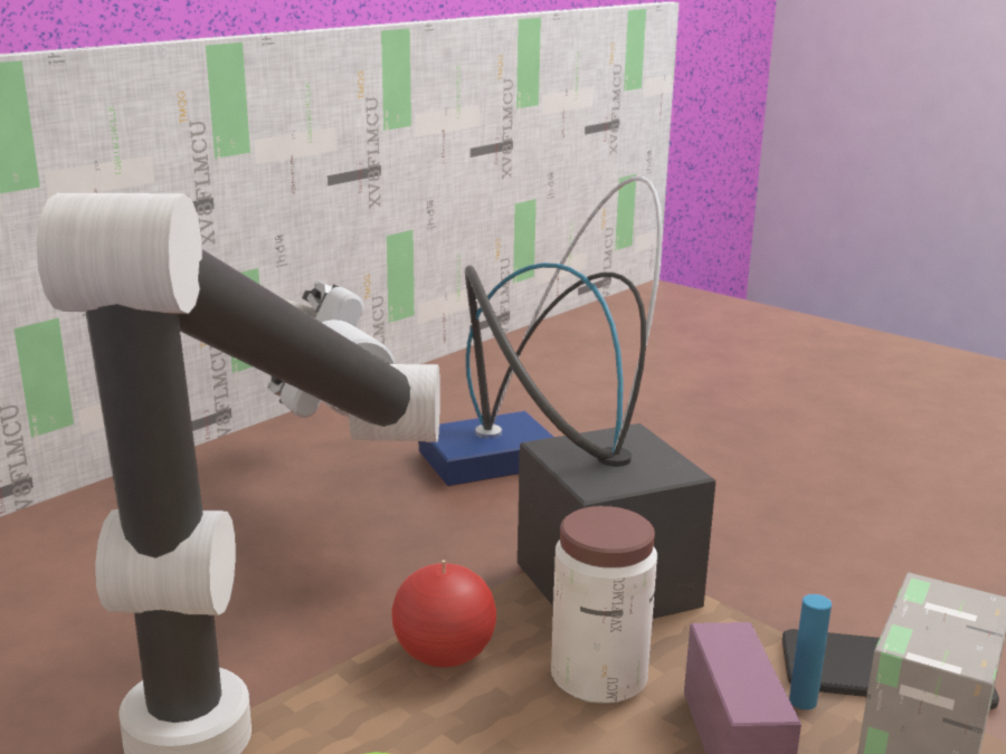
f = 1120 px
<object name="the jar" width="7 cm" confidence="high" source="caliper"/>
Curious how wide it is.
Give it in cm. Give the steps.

Actual size ≈ 7.0 cm (from the question)
So the width is 7.0 cm.
